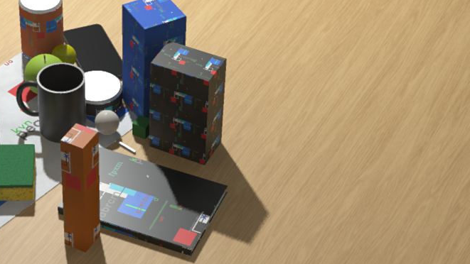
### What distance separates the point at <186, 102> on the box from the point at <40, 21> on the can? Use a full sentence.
Measured point to point, the point at <186, 102> on the box and the point at <40, 21> on the can are 0.34m apart.

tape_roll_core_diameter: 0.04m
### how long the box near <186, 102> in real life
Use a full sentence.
The overall length of the box near <186, 102> works out to 0.18m.

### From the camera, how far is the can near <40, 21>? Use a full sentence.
The can near <40, 21> sits 2.26m from the camera.

